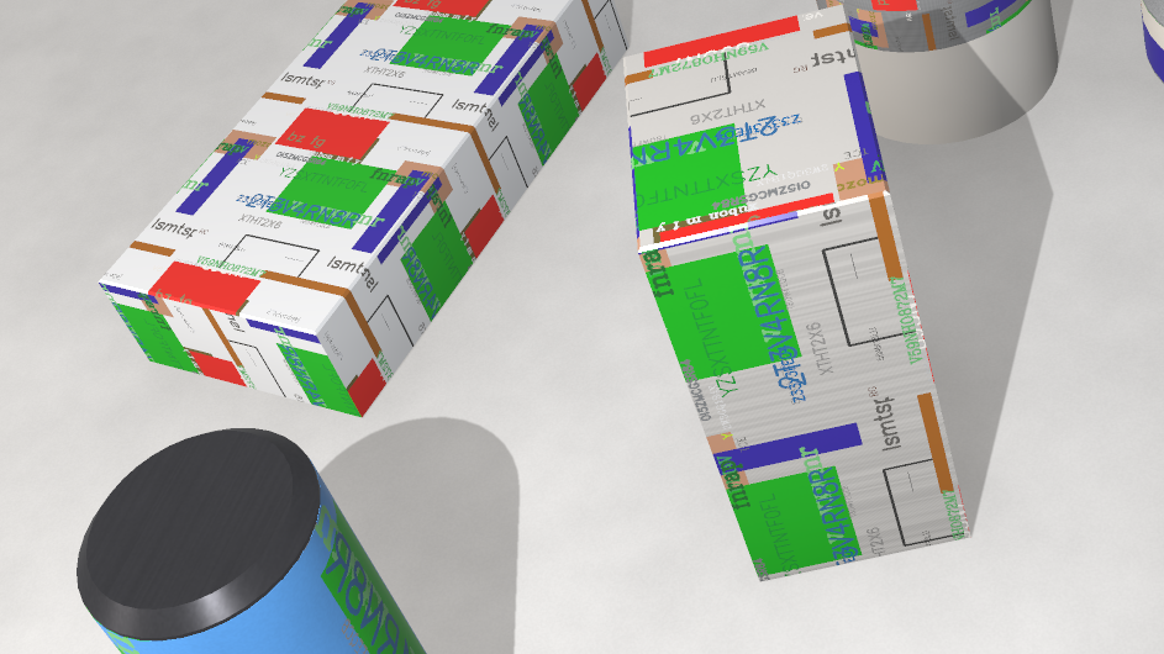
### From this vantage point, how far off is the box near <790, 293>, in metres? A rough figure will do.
Depth: 0.43 m.

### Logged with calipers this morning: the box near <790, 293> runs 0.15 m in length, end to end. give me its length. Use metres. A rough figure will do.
0.15 m.

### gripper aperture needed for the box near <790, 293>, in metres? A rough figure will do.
0.06 m wide.

